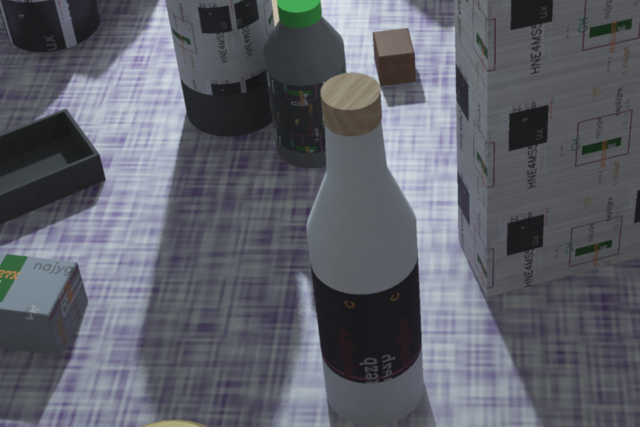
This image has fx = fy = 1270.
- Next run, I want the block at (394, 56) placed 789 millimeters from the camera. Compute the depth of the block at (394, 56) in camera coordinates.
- approximately 995 millimeters
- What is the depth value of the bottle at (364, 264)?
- approximately 671 millimeters
